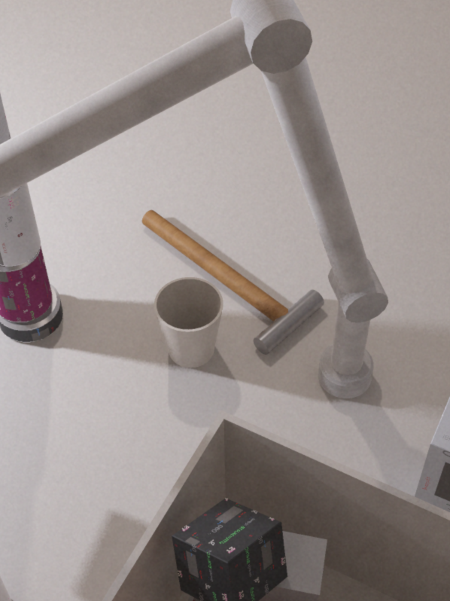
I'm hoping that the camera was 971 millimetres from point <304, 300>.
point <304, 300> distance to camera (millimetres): 1317
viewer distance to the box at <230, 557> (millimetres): 857
